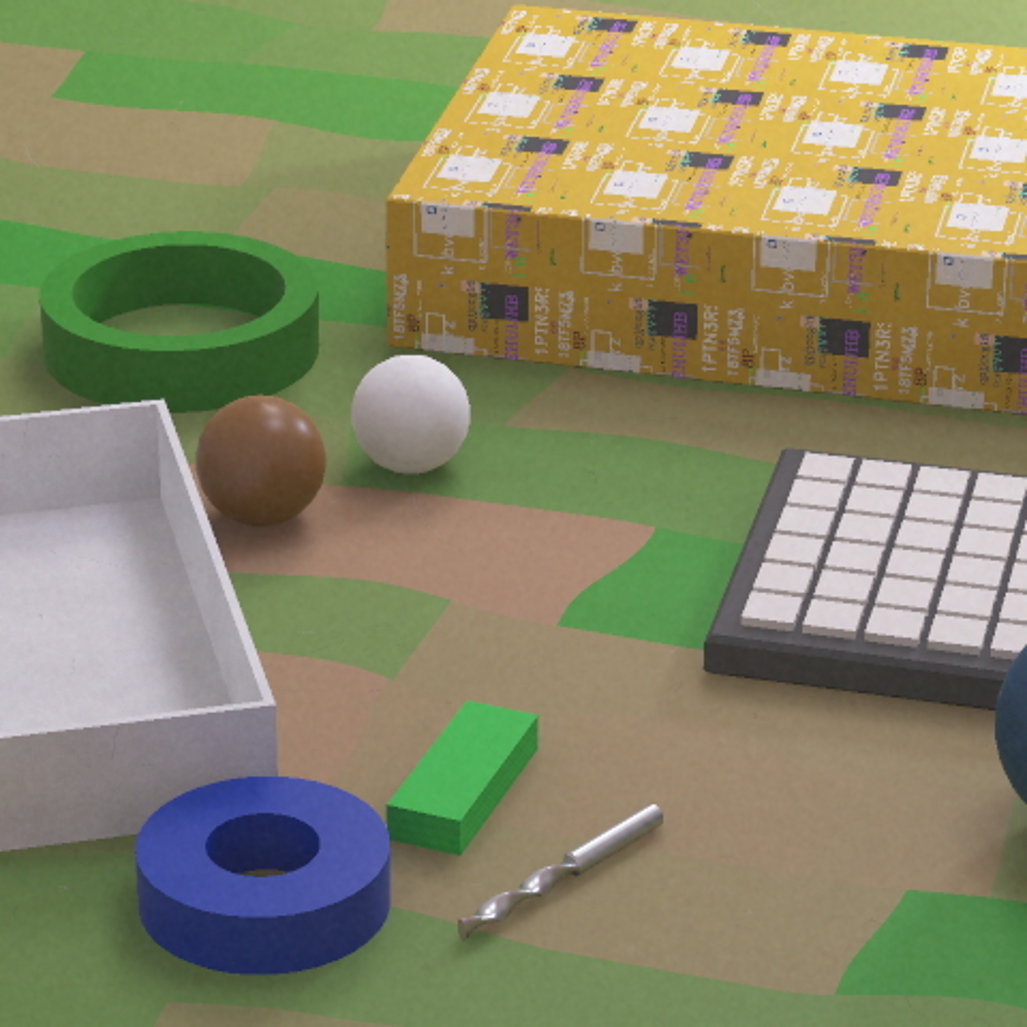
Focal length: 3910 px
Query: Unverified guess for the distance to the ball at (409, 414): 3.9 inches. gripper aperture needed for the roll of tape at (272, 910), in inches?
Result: about 2.7 inches
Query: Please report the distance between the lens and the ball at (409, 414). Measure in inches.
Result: about 50.8 inches
